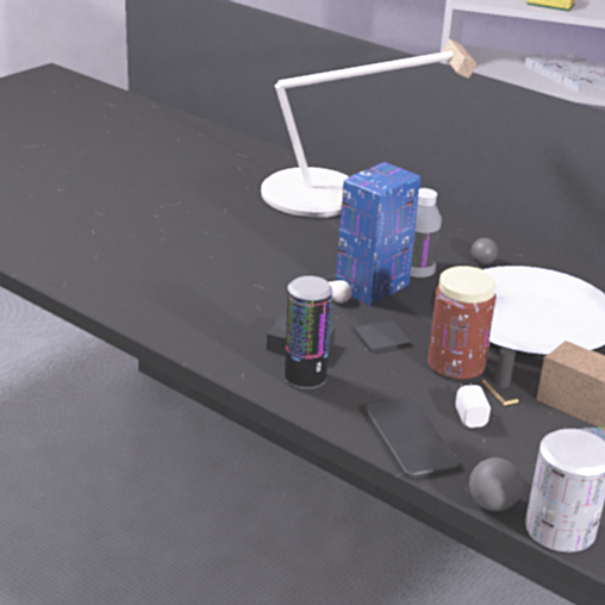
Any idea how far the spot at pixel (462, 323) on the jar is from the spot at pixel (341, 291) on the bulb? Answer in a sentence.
The 3D distance between the spot at pixel (462, 323) on the jar and the spot at pixel (341, 291) on the bulb comes to 0.24 m.

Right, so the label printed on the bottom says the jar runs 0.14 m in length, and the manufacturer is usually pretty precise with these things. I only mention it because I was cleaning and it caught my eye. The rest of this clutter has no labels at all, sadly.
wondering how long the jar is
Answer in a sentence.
The span of the jar along its longest direction is 0.14 m.

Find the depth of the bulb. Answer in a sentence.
In camera coordinates, the bulb has a depth of 1.58 m.

